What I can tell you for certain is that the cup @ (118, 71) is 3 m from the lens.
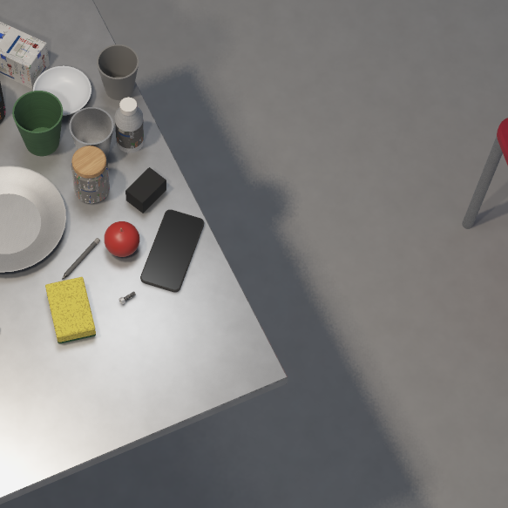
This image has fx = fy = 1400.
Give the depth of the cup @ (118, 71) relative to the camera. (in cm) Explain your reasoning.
Depth ≈ 300.0 cm, as given
No estimate is needed, so the answer is 300.0 cm.
